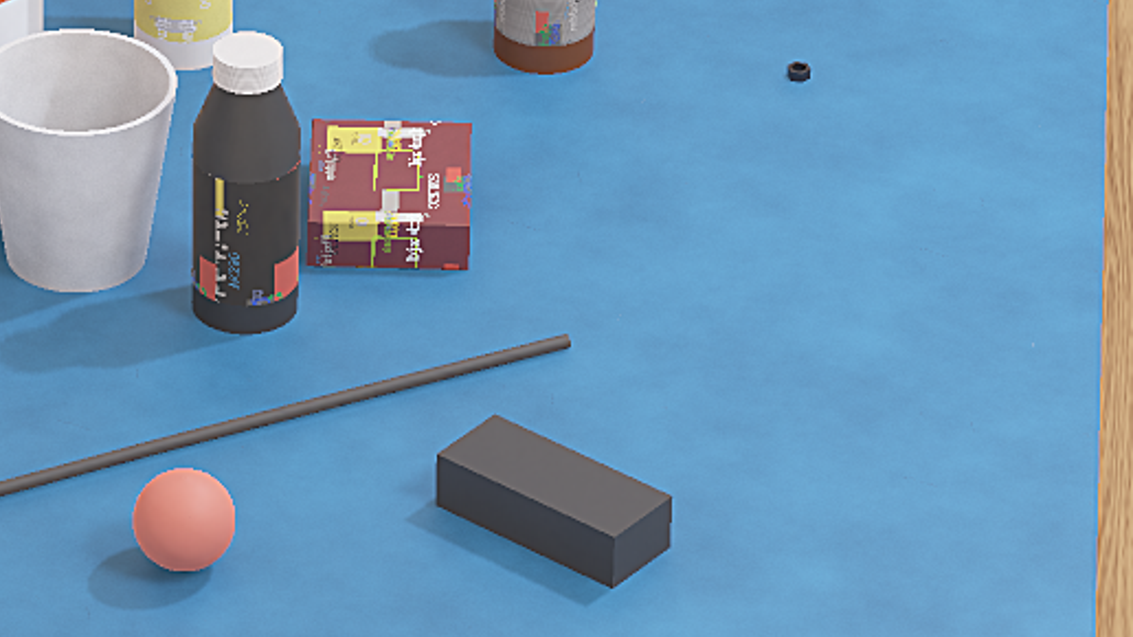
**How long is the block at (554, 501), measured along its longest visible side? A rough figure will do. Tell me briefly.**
The overall length of the block at (554, 501) works out to 0.1 m.

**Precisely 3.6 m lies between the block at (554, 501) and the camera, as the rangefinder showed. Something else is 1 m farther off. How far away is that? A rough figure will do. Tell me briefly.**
That would be 4.6 m.

